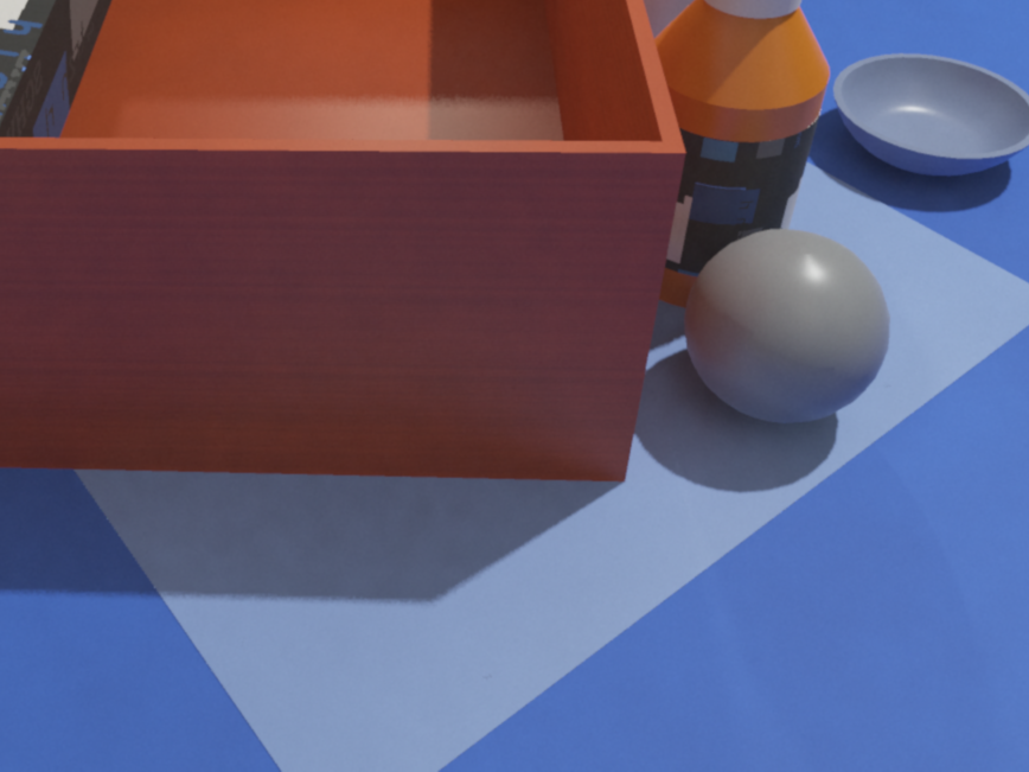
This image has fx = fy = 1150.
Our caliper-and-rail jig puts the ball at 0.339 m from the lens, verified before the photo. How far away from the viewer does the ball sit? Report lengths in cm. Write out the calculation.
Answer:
Distance = 33.9 cm (as stated)
No estimate is needed, so the answer is 33.9 cm.
